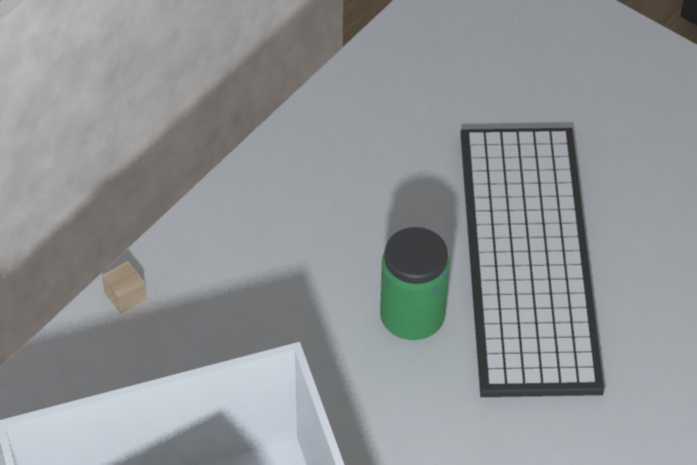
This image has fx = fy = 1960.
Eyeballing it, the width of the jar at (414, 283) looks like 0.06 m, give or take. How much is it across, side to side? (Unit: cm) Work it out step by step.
Distance from the camera ≈ 204.1 cm
Edge pixels: (381, 282), (447, 284)
Size in the image = √((447 - 381)² + (284 - 282)²) = 66 px
Actual size = distance from the camera · size in the image / focal length = 204.1 · 66 / 1960 = 6.9 cm
